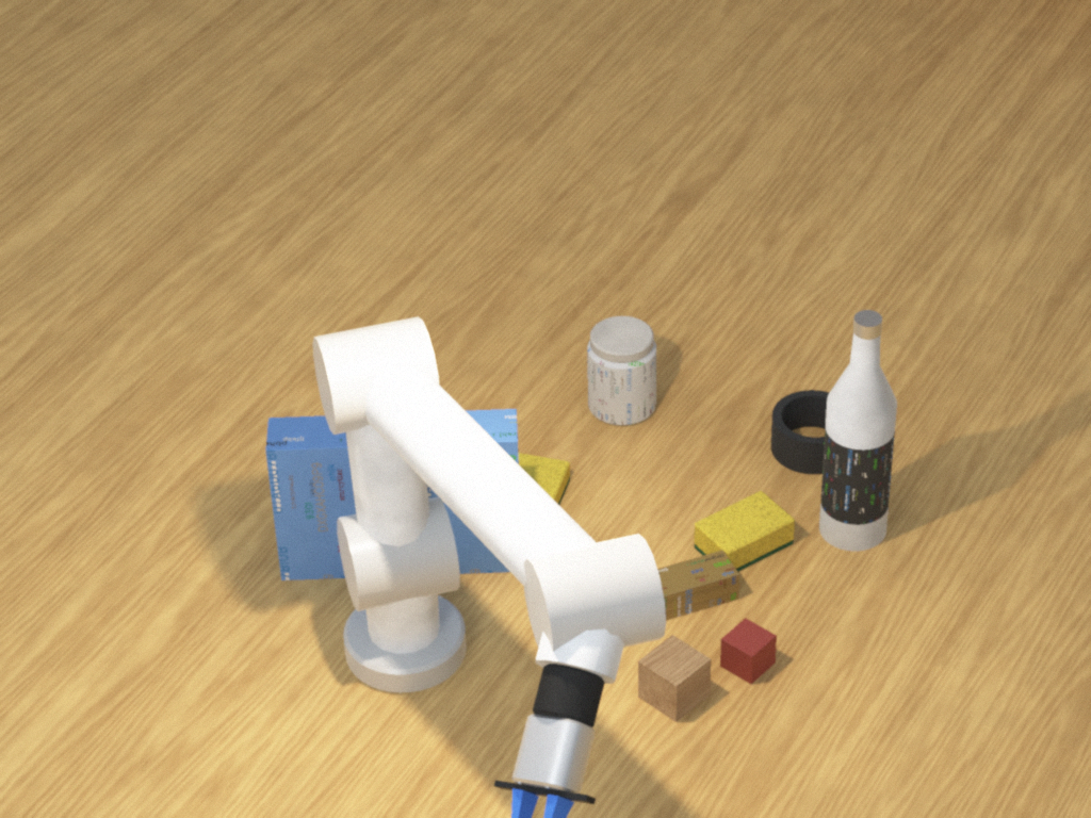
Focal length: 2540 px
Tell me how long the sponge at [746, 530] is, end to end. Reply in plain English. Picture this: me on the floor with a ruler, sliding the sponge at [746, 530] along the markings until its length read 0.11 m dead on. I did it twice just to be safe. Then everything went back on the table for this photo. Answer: 0.11 m end to end.
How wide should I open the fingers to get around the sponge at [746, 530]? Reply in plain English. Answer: 0.07 m
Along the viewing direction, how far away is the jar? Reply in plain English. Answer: The depth is 3.05 m.
